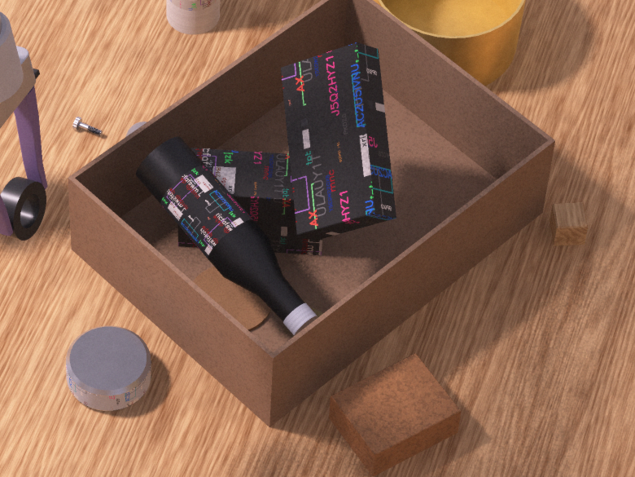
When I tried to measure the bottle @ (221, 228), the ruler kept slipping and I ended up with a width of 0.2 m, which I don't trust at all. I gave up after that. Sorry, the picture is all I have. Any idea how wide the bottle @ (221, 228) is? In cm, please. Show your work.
Distance from the camera ≈ 263.6 cm
Opposite edges: (208, 257), (252, 219)
Apparent size = √((252 - 208)² + (257 - 219)²) = 58 px
Focal length ≈ 2660 px
Physical size = distance from the camera × apparent size / focal length = 263.6 × 58 / 2660 = 5.7 cm
